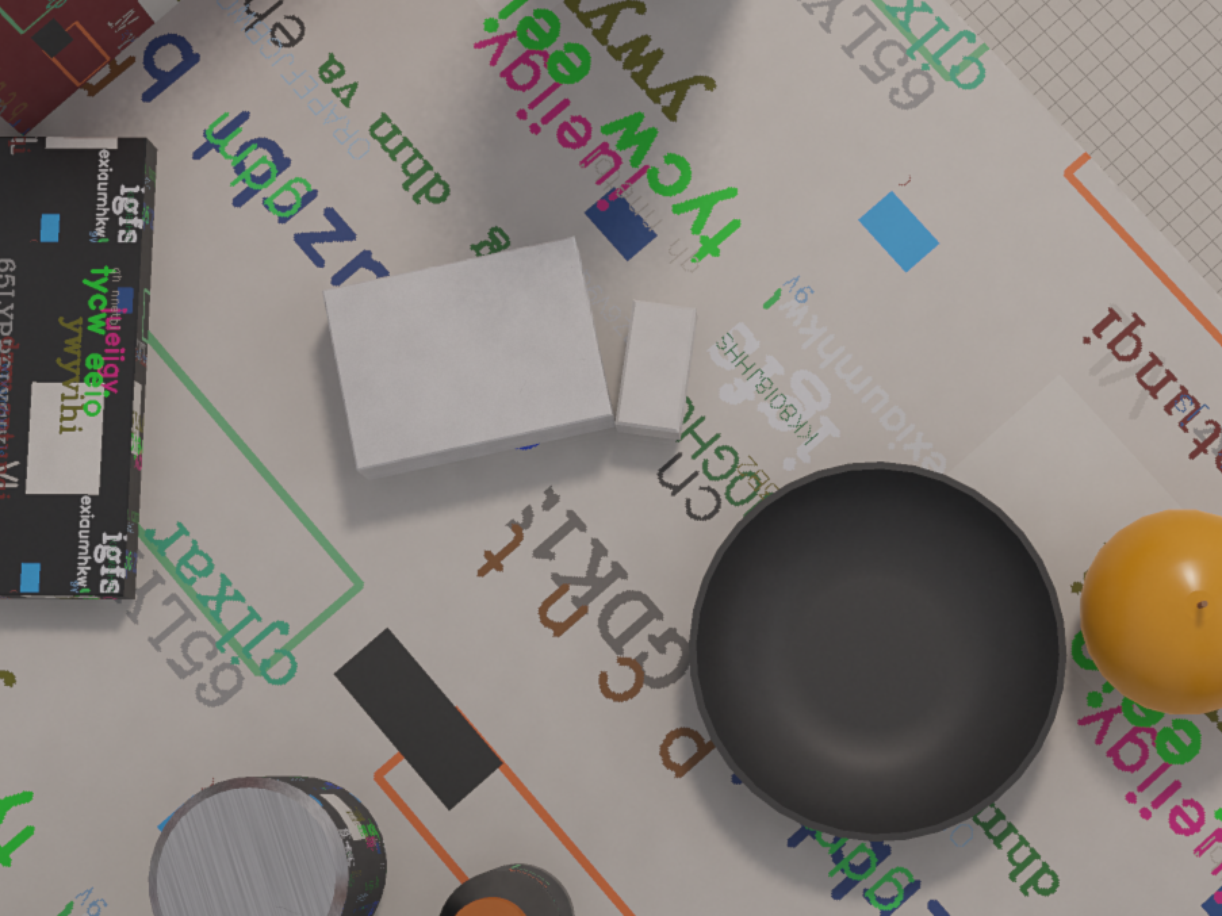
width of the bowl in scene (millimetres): 152
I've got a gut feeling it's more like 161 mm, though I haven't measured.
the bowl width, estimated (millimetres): 152
